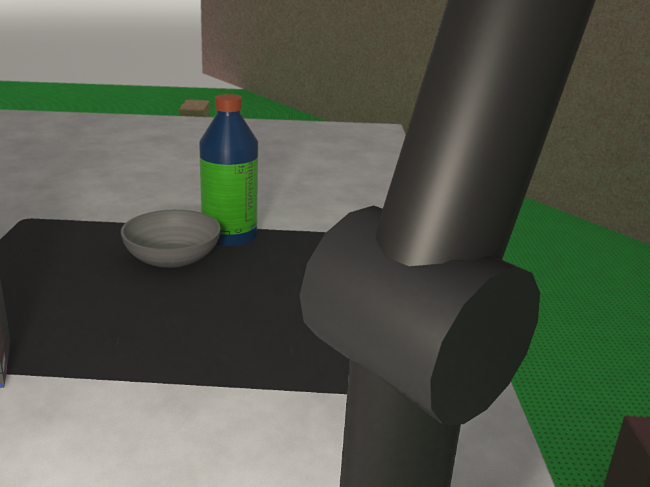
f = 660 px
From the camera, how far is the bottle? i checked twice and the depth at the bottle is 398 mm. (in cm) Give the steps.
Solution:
Depth ≈ 39.8 cm (given)
No estimate is needed, so the answer is 39.8 cm.
